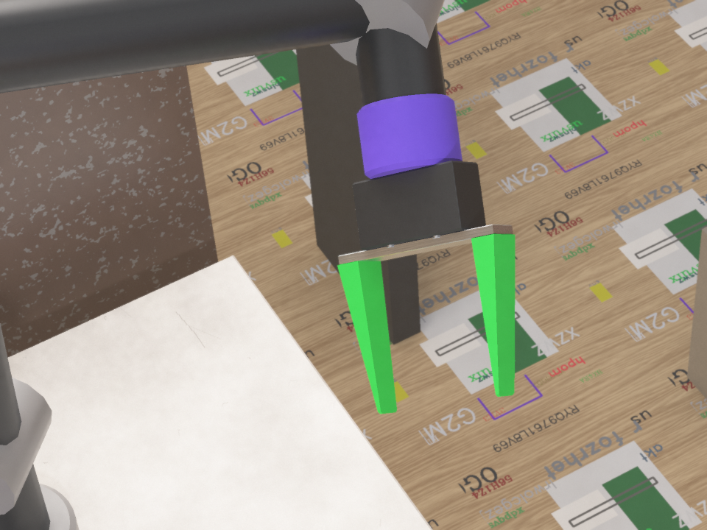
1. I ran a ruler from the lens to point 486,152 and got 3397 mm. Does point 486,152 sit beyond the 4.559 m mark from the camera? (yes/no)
No.
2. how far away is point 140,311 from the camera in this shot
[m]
1.895 m.
